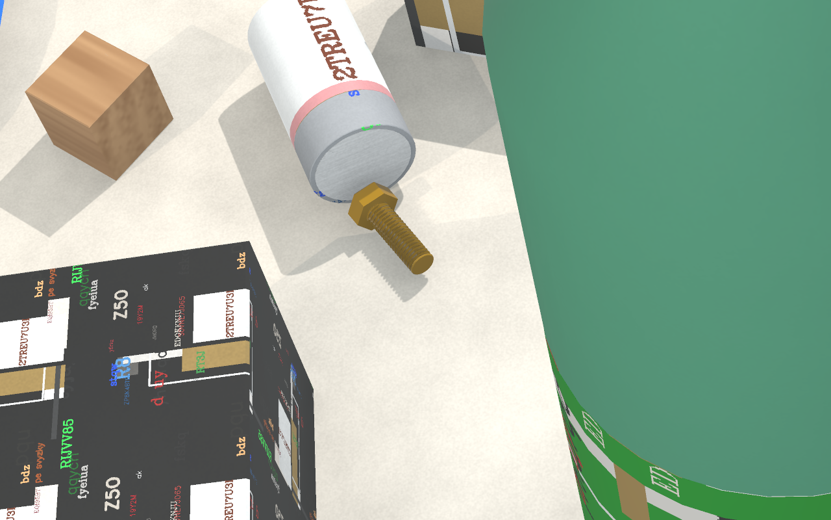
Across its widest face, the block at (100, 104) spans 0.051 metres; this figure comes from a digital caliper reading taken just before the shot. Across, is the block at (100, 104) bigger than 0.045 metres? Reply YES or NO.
YES
